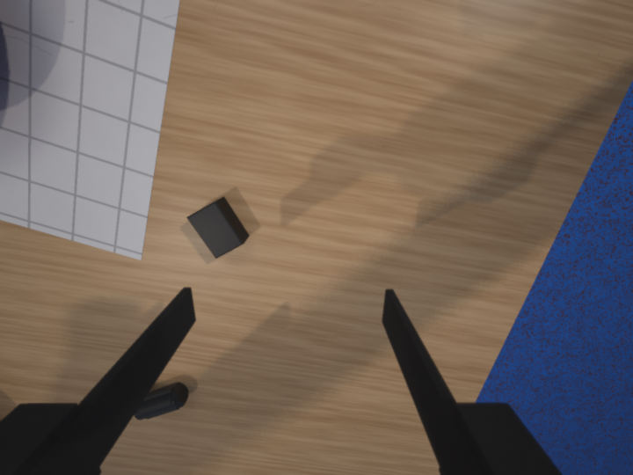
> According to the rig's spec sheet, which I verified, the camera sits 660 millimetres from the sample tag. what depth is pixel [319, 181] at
approximately 191 millimetres
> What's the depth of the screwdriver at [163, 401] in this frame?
approximately 230 millimetres
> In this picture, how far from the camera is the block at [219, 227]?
approximately 180 millimetres
